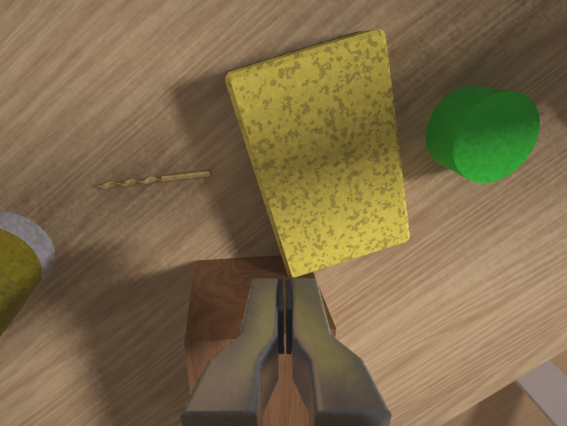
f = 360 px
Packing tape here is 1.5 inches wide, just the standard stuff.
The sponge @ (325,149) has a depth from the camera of 6 inches.
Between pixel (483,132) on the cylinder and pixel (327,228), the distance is 3.2 inches.
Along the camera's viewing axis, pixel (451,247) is 8.6 inches out.
